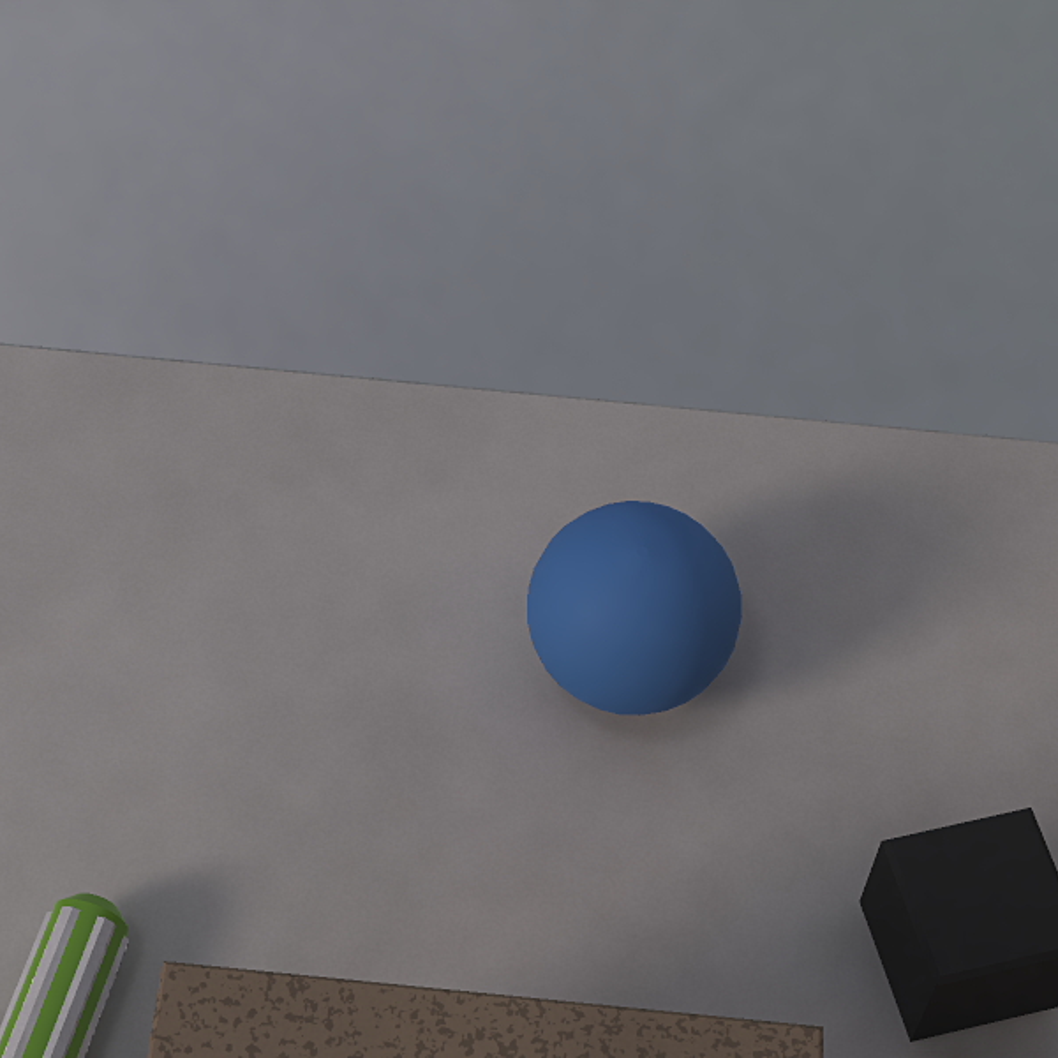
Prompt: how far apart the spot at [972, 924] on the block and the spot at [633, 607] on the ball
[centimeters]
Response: They're about 8.6 cm apart.

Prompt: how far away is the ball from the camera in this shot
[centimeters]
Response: Maybe 50.8 cm.

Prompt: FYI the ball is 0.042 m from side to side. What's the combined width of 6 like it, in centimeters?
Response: Going by the figure you gave, it's 25.2 cm.

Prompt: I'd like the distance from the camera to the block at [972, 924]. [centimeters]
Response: That's 48.8 cm.

